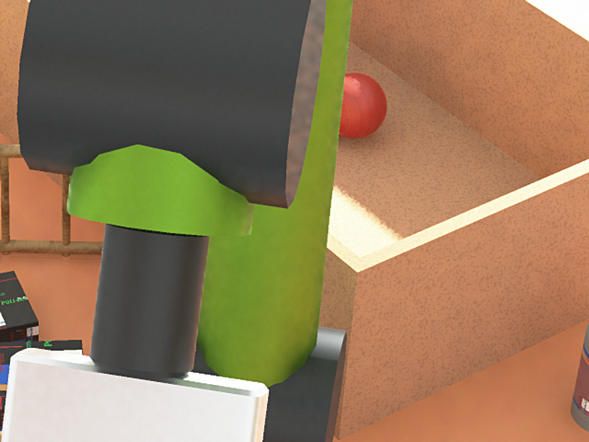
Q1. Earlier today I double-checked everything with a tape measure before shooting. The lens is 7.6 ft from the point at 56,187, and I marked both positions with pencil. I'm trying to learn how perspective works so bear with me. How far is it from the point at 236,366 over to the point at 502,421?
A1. 1.4 ft

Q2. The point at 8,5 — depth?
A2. 7.5 ft

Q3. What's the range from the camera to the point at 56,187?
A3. 7.6 ft

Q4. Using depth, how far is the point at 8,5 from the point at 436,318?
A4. 2 ft

